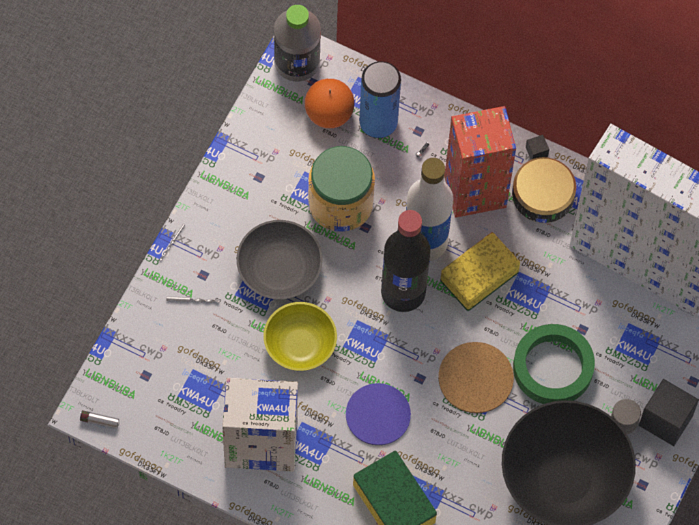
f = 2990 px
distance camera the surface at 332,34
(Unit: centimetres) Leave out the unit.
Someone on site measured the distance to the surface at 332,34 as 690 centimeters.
690
